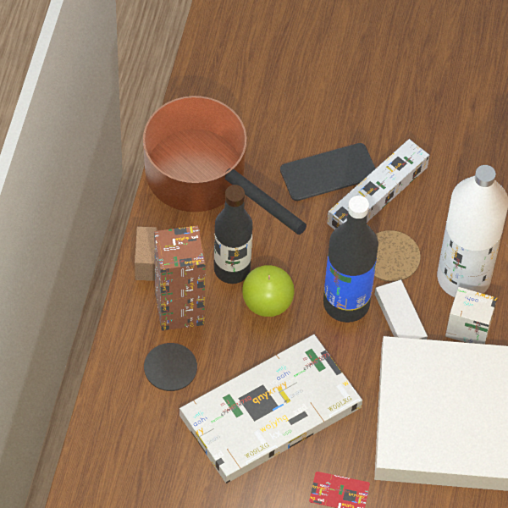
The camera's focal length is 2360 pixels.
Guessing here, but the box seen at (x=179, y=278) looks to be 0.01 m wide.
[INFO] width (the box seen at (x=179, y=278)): 0.08 m.
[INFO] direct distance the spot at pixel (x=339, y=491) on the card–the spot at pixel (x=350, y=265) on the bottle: 0.35 m.
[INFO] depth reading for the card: 3.64 m.
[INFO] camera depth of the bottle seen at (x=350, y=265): 3.64 m.
